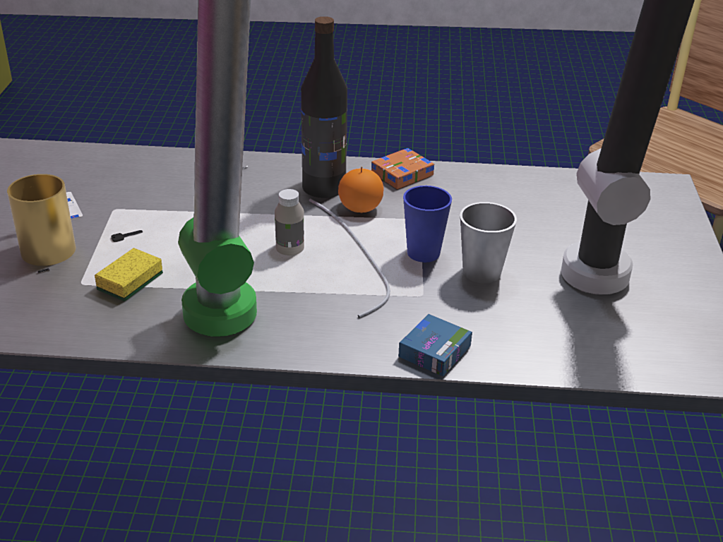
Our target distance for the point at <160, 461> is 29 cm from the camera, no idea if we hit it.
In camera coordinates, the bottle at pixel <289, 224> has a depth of 149 cm.
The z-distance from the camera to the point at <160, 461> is 229 cm.
